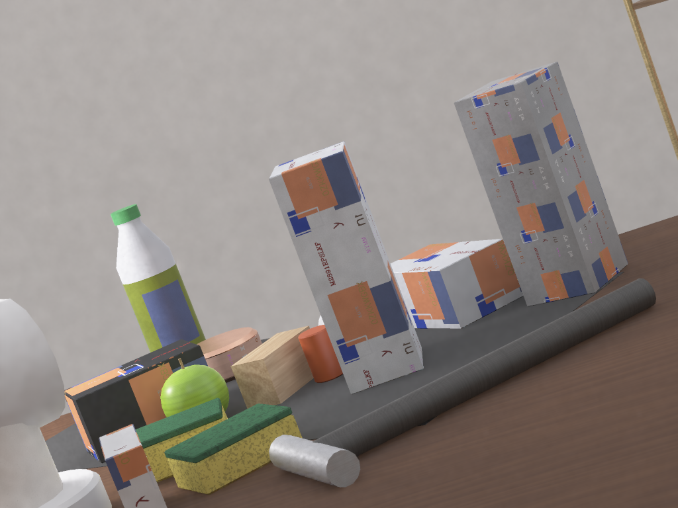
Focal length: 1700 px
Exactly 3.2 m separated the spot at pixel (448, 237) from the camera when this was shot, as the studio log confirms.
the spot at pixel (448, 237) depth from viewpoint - 3.2 m
